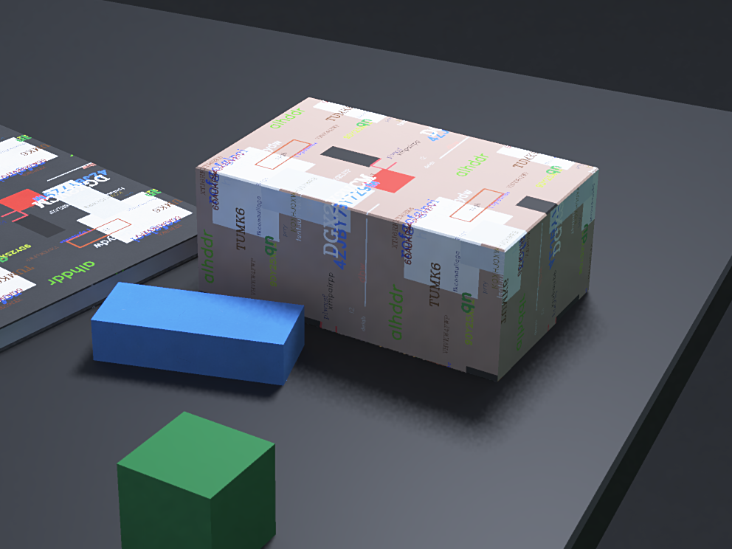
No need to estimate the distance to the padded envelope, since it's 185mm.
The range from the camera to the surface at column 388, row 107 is 1069mm.
